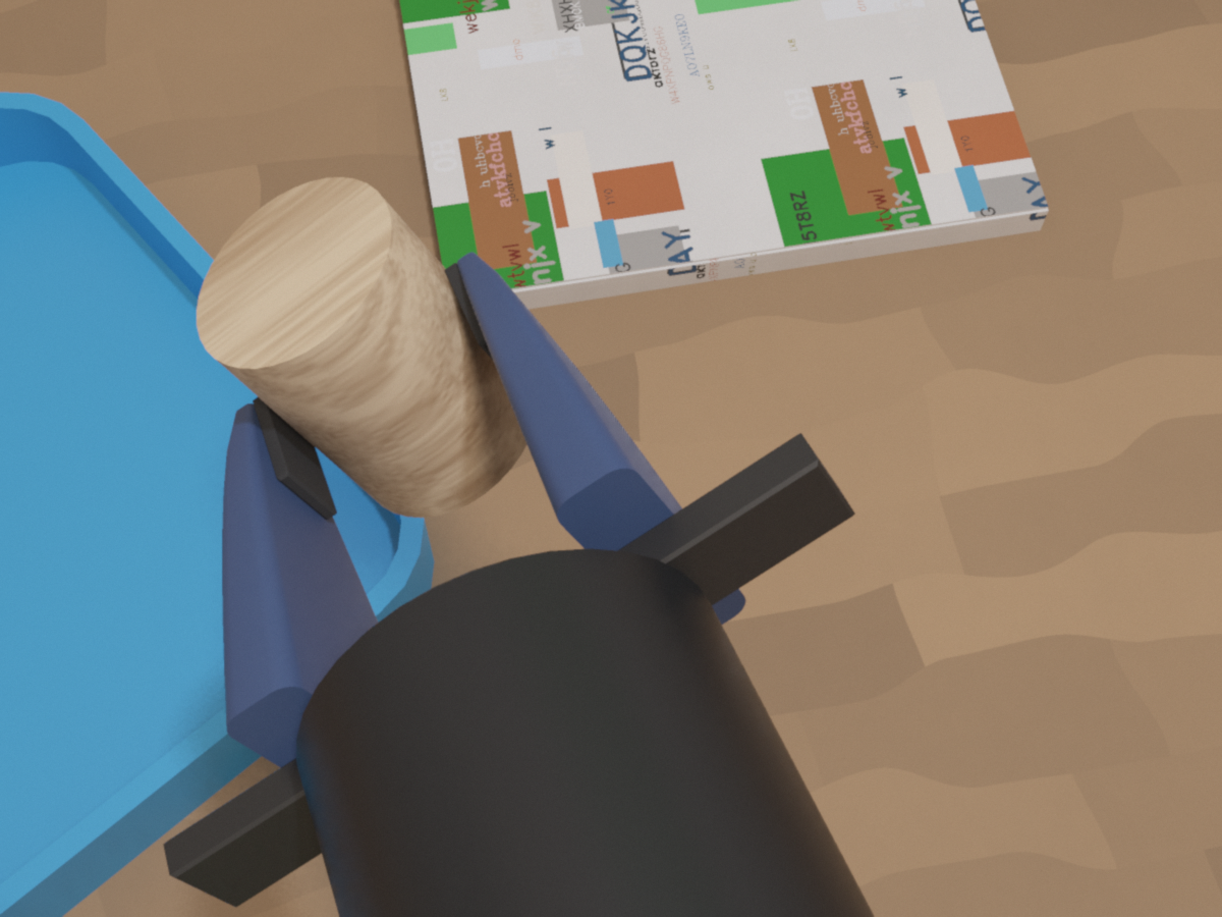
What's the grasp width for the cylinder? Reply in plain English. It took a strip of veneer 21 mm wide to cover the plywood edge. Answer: 33 mm
